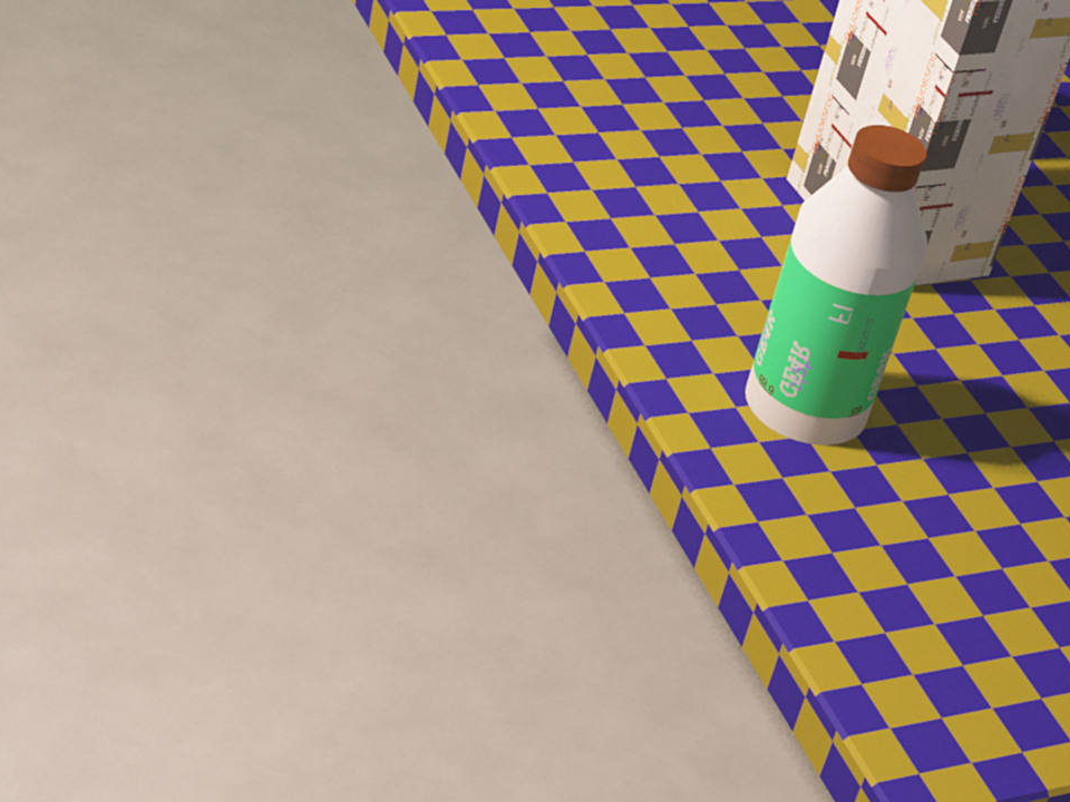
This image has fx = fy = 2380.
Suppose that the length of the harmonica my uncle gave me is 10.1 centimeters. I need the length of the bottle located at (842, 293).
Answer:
14.5 centimeters
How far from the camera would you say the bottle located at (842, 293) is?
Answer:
98.7 centimeters
